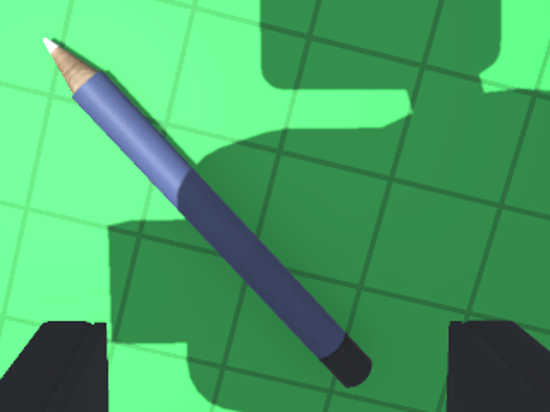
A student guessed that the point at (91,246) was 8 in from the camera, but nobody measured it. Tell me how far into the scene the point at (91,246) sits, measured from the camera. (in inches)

6.5 in

